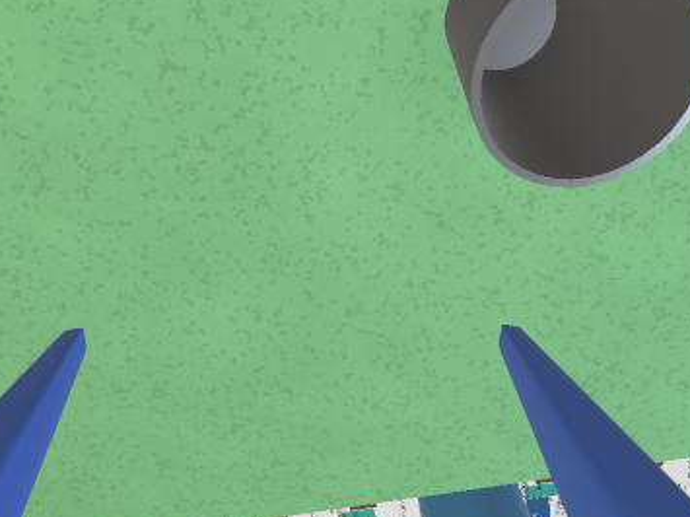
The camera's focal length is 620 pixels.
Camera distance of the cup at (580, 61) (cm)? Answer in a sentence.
The camera is separated from the cup at (580, 61) by 26.2 centimetres.
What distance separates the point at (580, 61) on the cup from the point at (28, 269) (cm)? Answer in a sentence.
The straight-line distance between the point at (580, 61) on the cup and the point at (28, 269) is 30.1 centimetres.
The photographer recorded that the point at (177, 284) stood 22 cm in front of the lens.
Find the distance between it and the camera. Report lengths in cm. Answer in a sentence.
The z-distance from the camera to the point at (177, 284) is 22 centimetres.
